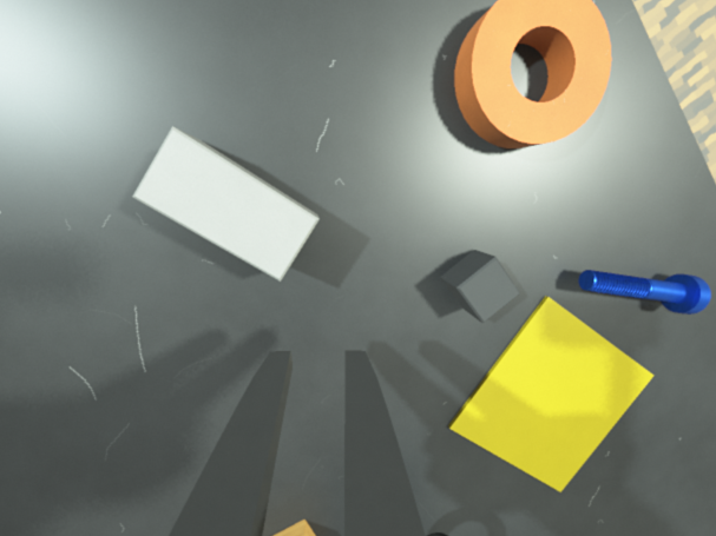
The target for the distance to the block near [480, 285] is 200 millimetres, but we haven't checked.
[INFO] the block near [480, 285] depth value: 171 millimetres
